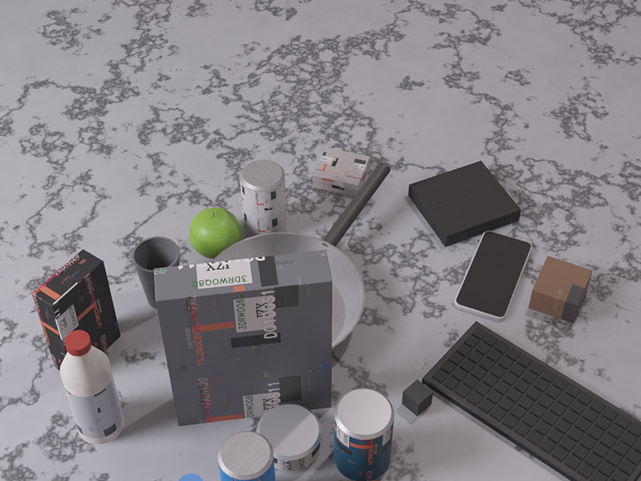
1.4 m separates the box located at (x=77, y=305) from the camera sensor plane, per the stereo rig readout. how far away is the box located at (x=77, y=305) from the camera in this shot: 1.4 m from the camera.
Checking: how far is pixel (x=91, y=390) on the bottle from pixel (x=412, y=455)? Straight line: 0.42 m.
